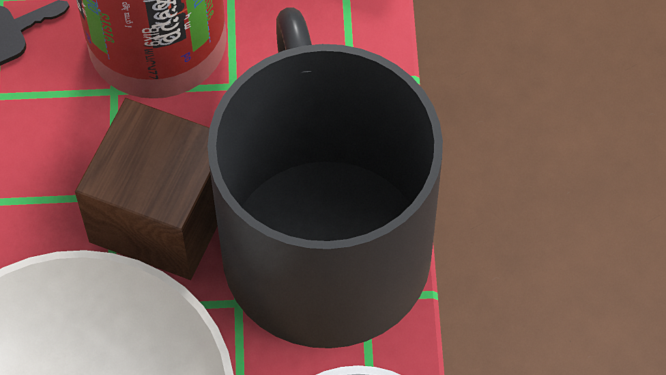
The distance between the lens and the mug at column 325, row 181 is 69.8 cm.
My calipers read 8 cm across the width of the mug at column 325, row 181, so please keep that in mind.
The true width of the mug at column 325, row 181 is 8 cm.
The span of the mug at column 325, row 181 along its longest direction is 11.7 cm.
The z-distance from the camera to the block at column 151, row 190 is 64.9 cm.
